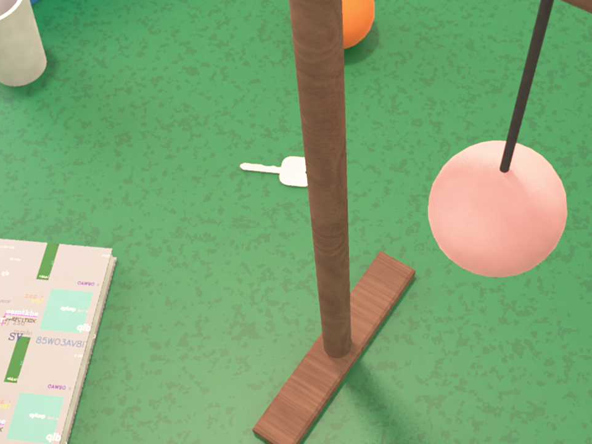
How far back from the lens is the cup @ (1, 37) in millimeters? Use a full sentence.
Seen from the camera, the cup @ (1, 37) lies at a depth of 694 mm.
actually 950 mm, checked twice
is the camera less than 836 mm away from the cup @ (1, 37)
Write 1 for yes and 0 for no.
0
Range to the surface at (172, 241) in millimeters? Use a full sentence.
In camera coordinates, the surface at (172, 241) has a depth of 913 mm.
